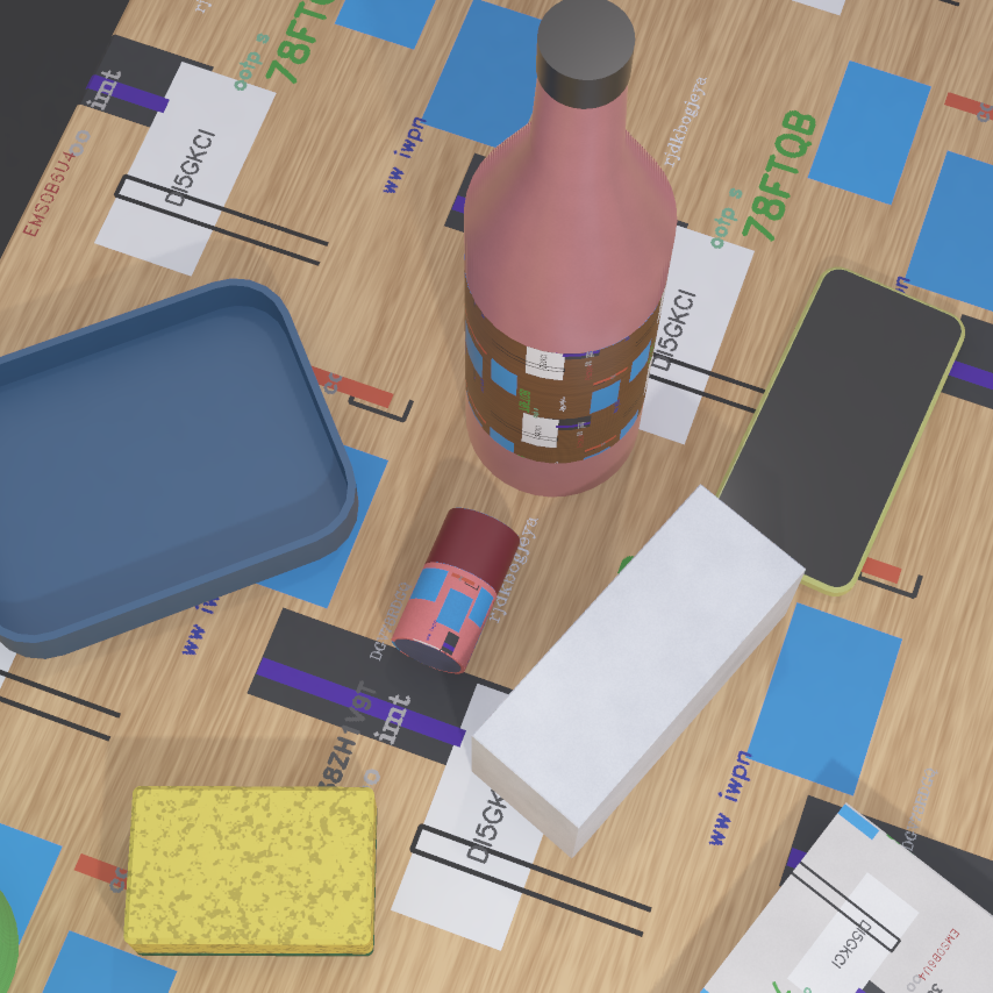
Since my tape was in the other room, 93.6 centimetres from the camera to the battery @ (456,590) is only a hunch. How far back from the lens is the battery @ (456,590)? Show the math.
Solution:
Physical size ≈ 6.6 cm
Edge pixels: (424, 663), (488, 515)
Size in pixels = √((488 - 424)² + (663 - 515)²) = 161 px
Focal length ≈ 2160 px
Depth = focal length × physical size / size in pixels = 2160 × 6.6 / 161 = 88.5 cm
